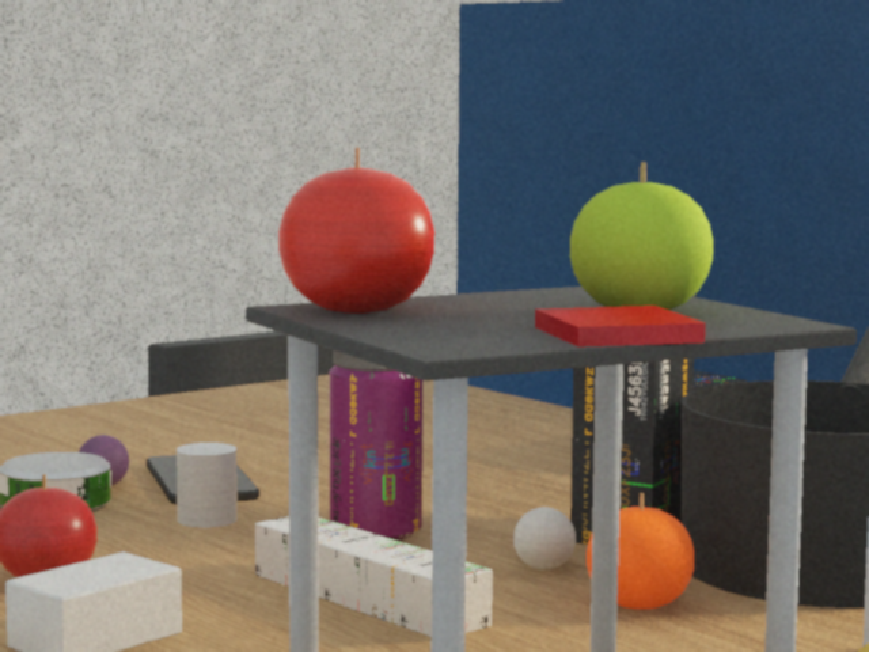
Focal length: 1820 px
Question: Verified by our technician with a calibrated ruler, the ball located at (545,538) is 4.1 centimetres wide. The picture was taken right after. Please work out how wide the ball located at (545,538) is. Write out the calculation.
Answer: Real size = 4.1 cm, as given
Answer: 4.1 cm
